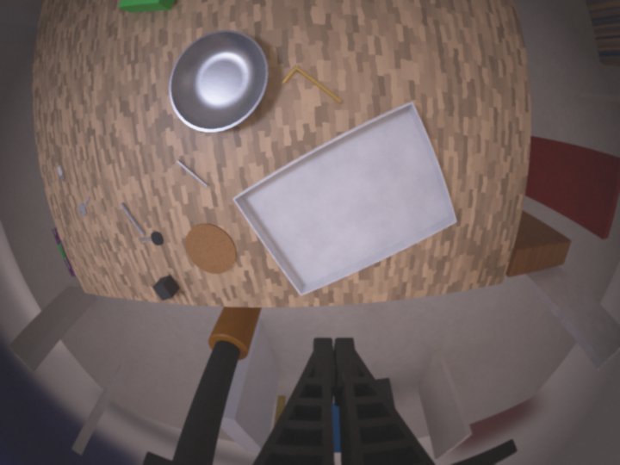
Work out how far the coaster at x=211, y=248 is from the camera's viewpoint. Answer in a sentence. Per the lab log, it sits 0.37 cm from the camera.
About 0.369 m, going by the photo. Is 0.37 cm a typo?
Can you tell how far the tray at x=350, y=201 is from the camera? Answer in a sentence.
I'd say 0.329 m.
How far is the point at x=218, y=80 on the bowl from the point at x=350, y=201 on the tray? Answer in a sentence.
I'd say 0.248 m.
